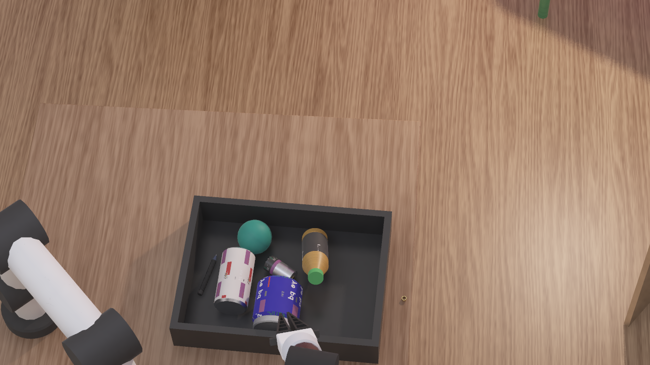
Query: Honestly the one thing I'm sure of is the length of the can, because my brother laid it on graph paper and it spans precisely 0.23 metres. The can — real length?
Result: 0.23 metres
